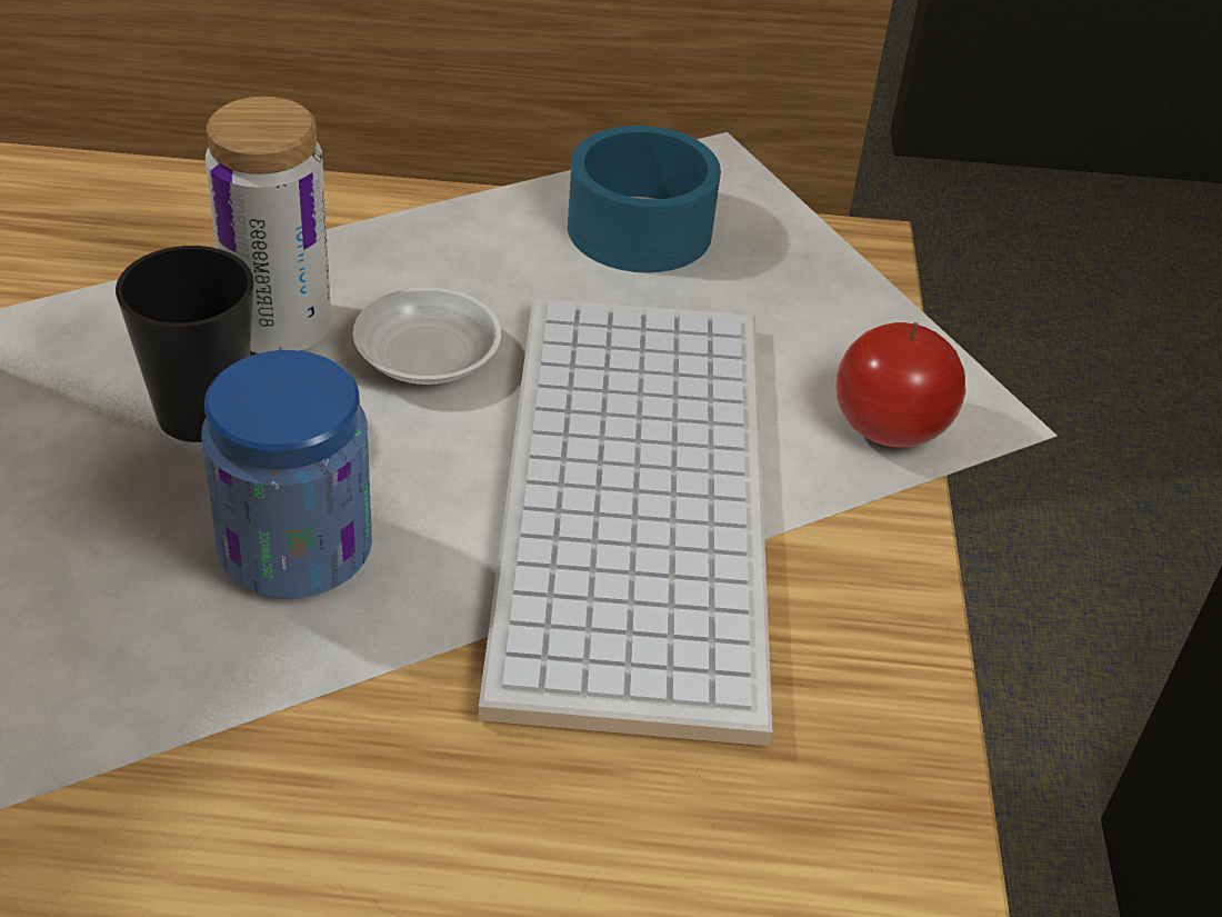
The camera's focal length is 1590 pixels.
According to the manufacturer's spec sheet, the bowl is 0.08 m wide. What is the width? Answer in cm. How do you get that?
Actual size ≈ 8.0 cm (as stated)
Answer: 8.0 cm
